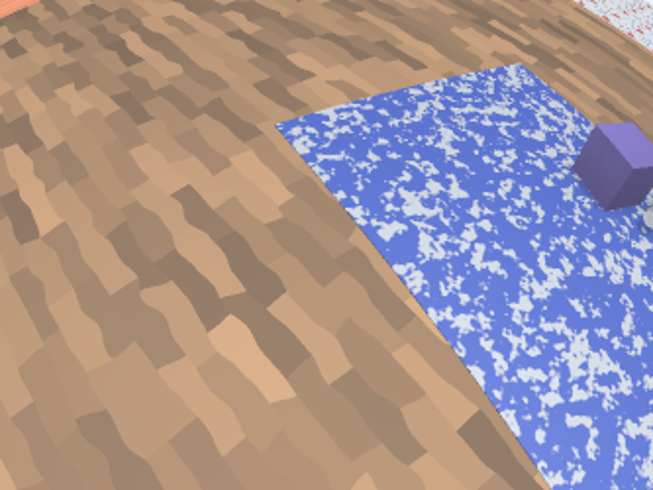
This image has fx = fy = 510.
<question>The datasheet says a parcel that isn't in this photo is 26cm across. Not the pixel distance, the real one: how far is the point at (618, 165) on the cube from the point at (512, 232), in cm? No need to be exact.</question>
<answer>8cm</answer>
